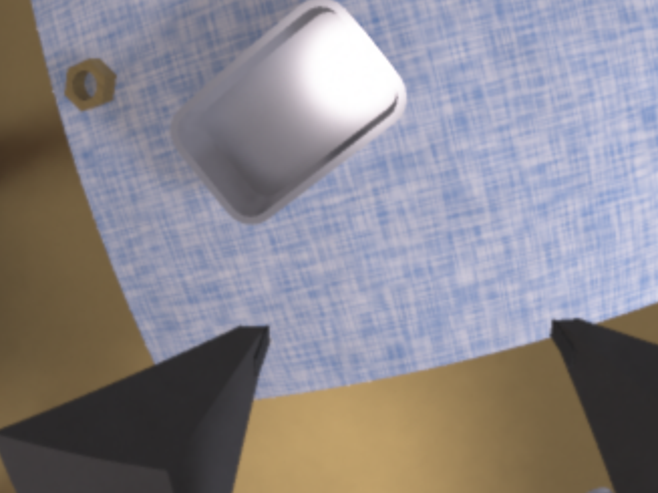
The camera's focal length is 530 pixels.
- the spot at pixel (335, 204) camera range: 427 millimetres
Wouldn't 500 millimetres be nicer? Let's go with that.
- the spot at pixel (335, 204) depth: 427 millimetres
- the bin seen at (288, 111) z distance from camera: 401 millimetres
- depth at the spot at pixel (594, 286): 431 millimetres
